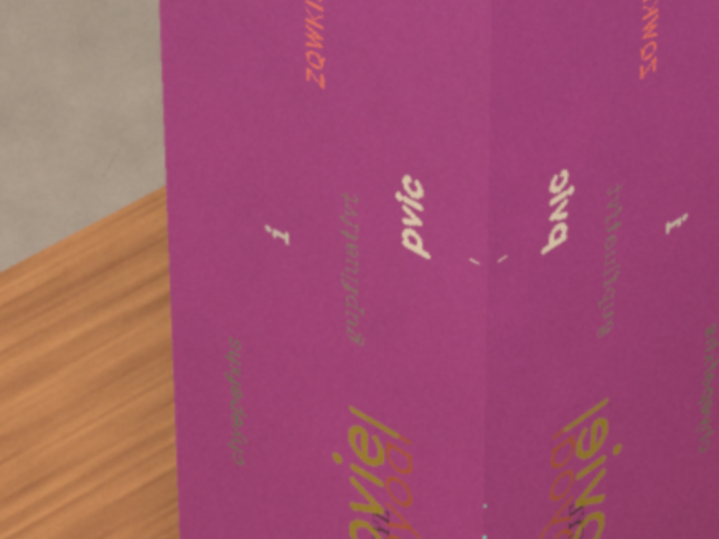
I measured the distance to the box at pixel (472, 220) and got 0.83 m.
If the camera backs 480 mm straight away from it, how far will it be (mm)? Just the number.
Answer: 1310
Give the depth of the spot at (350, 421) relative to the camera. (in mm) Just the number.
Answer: 888
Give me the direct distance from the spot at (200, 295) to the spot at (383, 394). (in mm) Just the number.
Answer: 52
